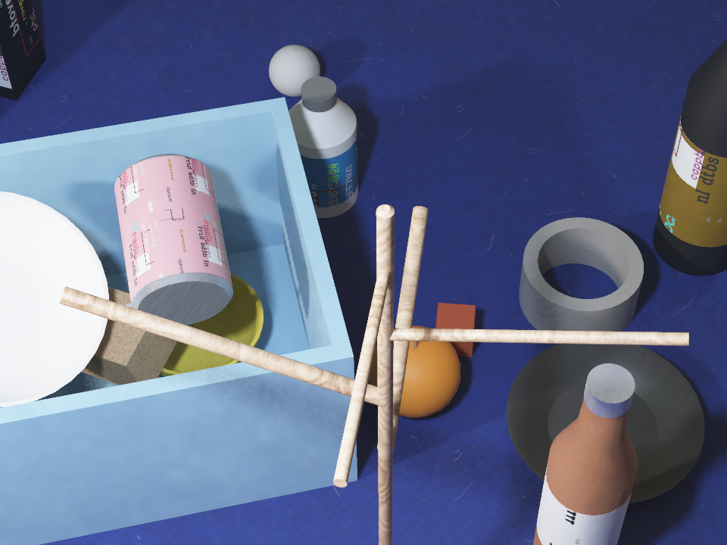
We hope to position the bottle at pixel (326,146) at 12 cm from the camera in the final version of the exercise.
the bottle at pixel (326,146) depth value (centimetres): 119
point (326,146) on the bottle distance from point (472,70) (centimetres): 25
